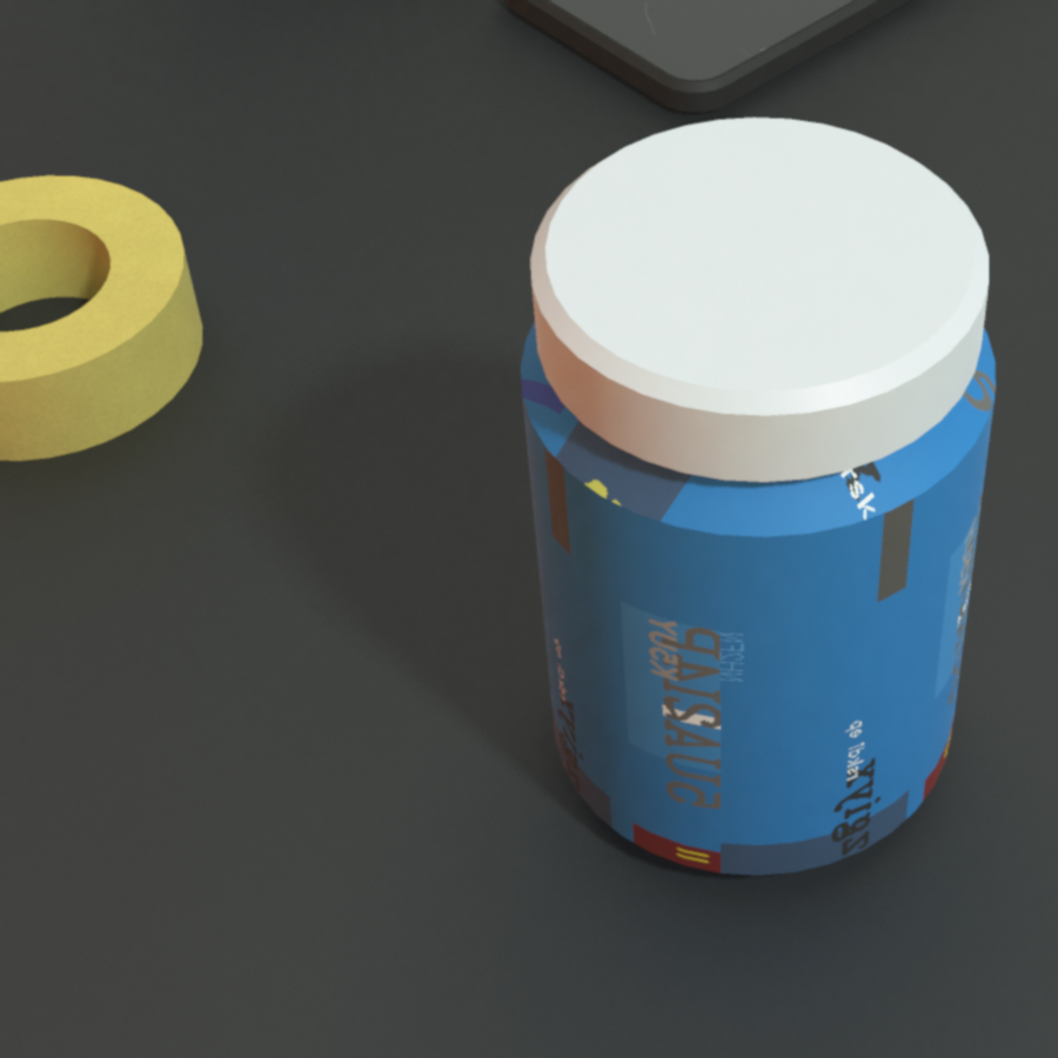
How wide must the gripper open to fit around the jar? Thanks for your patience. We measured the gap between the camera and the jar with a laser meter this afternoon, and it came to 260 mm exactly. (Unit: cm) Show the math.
Distance from the camera = 26.0 cm (from the question)
Edge pixels: (534, 510), (983, 482)
Span in the image = √((983 - 534)² + (510 - 482)²) = 450 px
Focal length ≈ 2110 px
True span = distance from the camera · span in the image / focal length = 26.0 · 450 / 2110 = 5.5 cm
